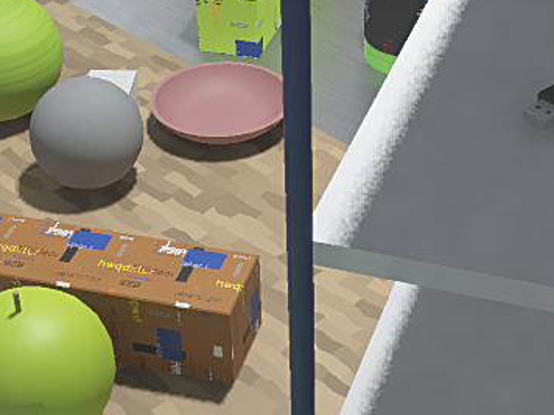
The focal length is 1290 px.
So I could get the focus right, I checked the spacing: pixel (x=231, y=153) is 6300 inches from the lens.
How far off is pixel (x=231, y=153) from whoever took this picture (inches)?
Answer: About 30.3 inches, going by the photo. Is 6300 inches a typo?
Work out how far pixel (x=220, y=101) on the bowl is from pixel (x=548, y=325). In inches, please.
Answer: about 11 inches
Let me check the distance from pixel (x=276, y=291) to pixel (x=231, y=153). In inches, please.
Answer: about 5.1 inches
